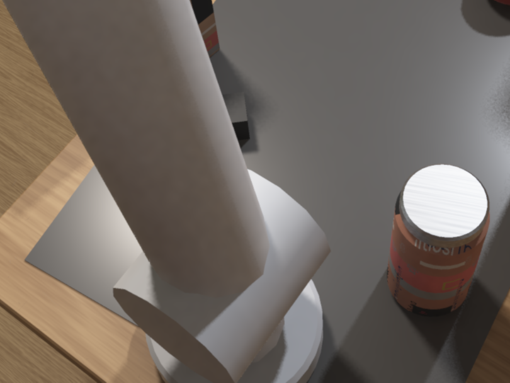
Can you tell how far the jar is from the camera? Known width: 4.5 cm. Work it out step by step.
Real size ≈ 4.5 cm (from the question)
Edges: (392, 229), (480, 251)
Size in pixels = sqrt((480 - 392)^2 + (251 - 229)^2) = 91 px
Focal length ≈ 940 px
Distance from the camera = focal length * real size / size in pixels = 940 * 4.5 / 91 = 46.5 cm
